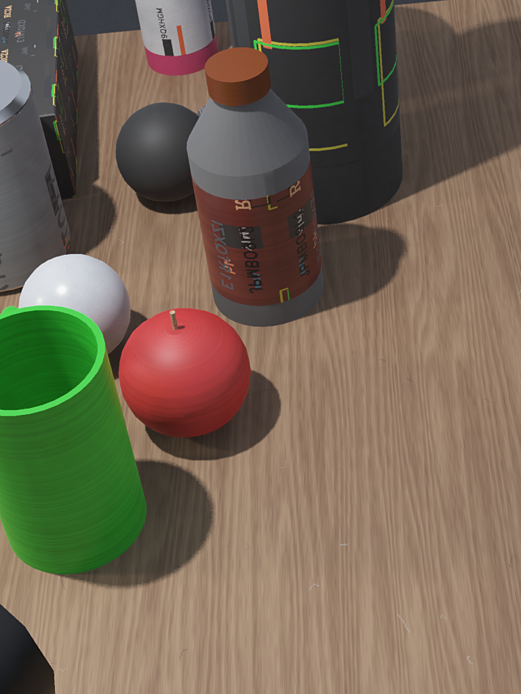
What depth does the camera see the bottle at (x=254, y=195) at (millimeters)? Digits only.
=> 670
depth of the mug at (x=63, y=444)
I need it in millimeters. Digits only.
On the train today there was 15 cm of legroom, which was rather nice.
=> 570
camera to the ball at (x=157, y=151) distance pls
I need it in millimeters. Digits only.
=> 776
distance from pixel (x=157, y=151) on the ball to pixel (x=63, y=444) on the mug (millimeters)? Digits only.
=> 255
